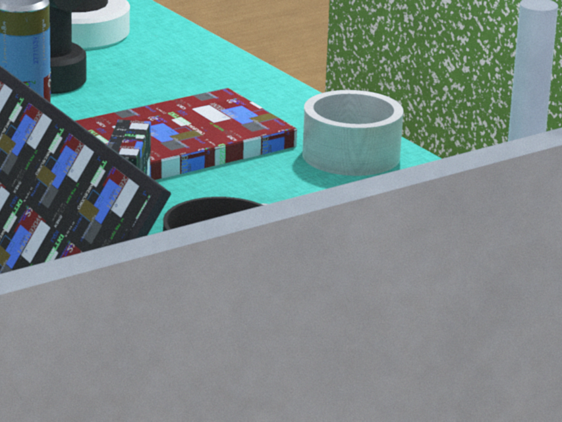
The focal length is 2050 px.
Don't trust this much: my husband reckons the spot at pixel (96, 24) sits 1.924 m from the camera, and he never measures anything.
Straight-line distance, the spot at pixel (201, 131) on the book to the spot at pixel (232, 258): 0.845 m.
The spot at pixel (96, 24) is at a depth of 2.155 m.
